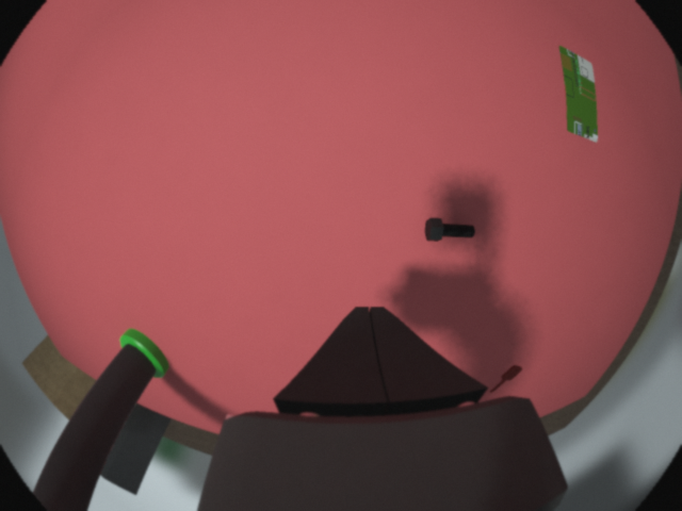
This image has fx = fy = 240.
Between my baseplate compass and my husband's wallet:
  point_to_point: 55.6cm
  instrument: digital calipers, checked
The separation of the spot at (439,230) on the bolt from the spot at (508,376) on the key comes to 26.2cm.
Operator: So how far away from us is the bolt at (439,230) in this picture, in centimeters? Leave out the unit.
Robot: 15.7
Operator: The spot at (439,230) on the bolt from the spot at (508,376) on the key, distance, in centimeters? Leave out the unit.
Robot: 26.2
